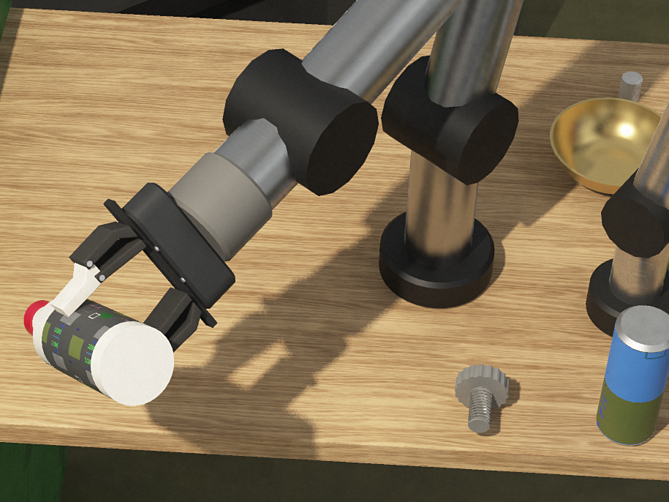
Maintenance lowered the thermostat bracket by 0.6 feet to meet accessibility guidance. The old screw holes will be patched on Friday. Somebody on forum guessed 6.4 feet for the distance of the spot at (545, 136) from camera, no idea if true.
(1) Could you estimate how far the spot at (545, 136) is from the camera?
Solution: Roughly 6.3 feet.
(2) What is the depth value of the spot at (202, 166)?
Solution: 4.6 feet from the camera.
